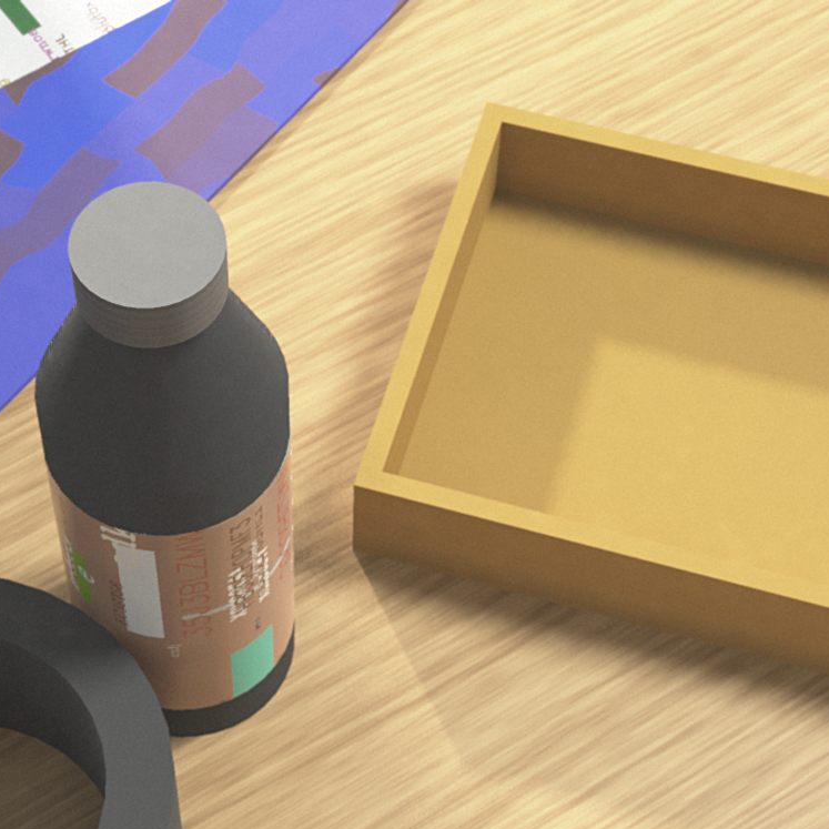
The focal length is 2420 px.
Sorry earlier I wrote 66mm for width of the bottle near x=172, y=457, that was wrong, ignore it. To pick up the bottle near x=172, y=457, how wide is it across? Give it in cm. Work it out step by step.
Depth ~ 50.1 cm
Edge pixels: (45, 463), (289, 455)
Apparent size = sqrt((289 - 45)**2 + (463 - 455)**2) = 244 px
Actual size = depth * apparent size / focal length = 50.1 * 244 / 2420 = 5.1 cm
